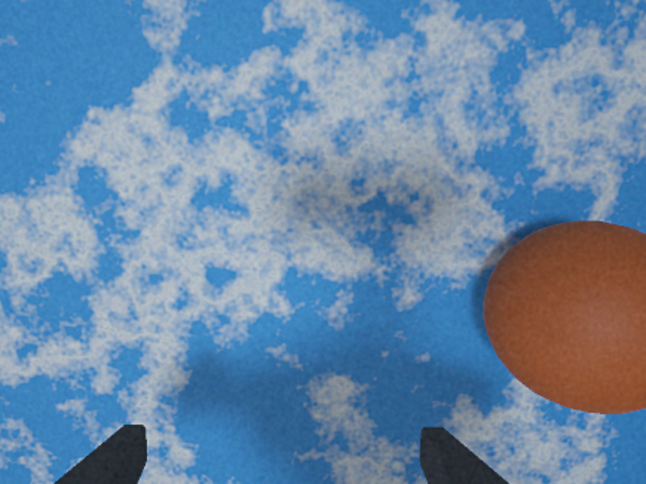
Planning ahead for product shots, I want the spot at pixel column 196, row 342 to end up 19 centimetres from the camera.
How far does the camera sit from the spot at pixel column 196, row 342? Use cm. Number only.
19.9
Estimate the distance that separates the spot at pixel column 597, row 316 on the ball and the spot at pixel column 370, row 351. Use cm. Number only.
9.1
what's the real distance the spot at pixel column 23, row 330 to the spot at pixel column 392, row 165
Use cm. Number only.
17.4
